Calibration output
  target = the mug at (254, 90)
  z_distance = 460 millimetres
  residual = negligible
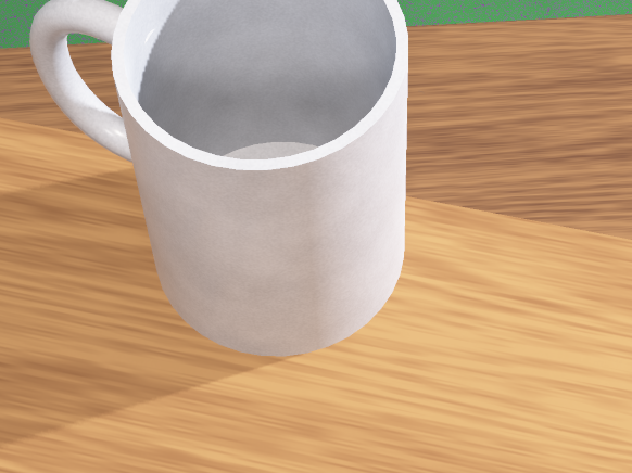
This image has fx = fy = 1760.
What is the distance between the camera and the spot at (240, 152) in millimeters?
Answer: 480 millimetres
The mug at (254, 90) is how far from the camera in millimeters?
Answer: 460 millimetres
